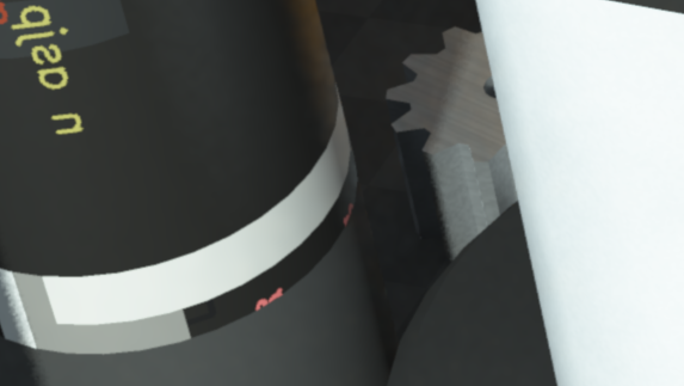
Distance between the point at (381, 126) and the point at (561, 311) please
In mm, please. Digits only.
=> 139
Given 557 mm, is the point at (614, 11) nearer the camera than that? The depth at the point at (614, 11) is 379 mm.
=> Yes.
